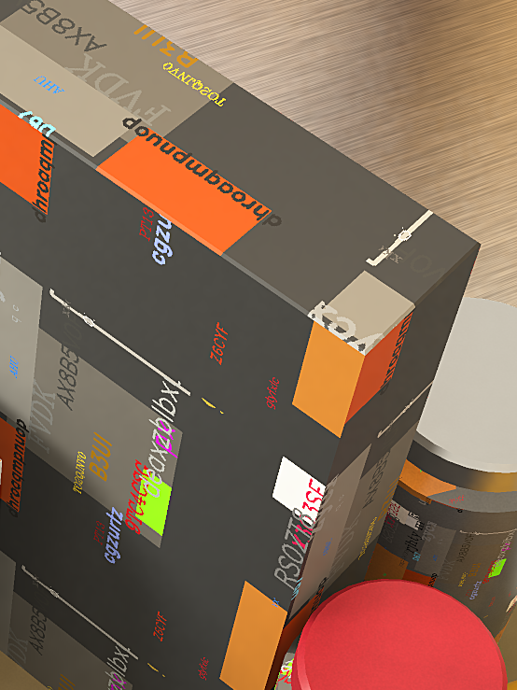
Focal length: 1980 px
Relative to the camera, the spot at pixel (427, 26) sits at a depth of 197 centimeters.
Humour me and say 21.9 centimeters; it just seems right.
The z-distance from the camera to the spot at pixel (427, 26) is 197 centimeters.
